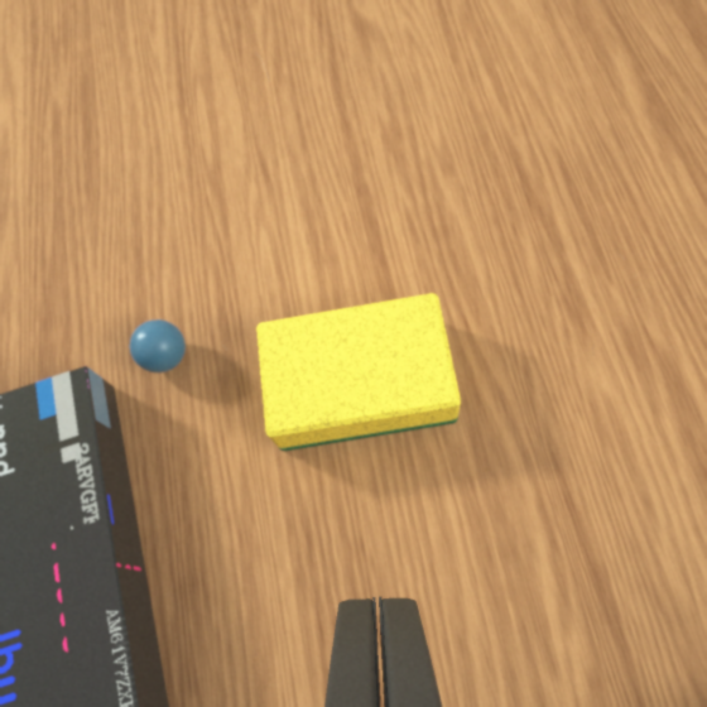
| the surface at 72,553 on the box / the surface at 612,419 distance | 25.2 centimeters |
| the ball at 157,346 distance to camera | 32.1 centimeters |
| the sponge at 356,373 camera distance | 29.9 centimeters |
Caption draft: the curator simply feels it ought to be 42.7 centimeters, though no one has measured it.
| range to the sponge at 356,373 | 29.9 centimeters |
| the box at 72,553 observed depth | 27.9 centimeters |
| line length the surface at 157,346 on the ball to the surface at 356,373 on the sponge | 10.2 centimeters |
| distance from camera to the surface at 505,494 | 30.1 centimeters |
